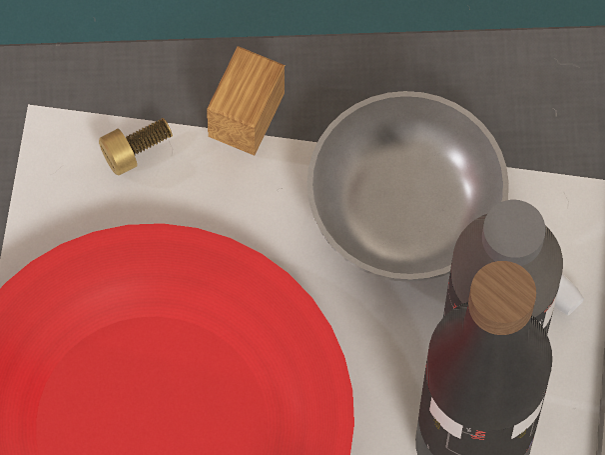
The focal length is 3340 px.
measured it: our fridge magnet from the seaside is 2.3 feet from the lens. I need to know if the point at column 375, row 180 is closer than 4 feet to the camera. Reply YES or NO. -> NO.
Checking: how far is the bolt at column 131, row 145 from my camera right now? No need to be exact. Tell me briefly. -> Close to 6 feet.
